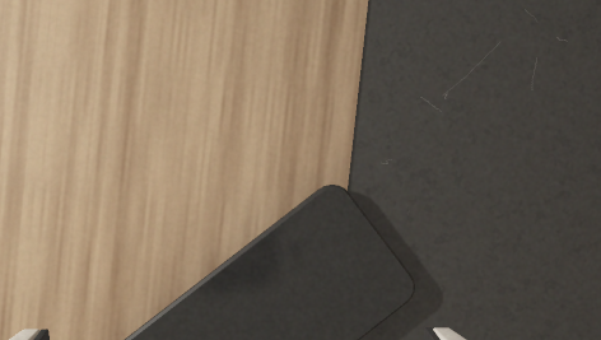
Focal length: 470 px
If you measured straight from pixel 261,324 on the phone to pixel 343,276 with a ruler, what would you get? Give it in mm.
47mm.

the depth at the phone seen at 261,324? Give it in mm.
230mm.

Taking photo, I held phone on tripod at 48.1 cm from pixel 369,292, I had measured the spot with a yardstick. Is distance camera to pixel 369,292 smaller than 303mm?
No.

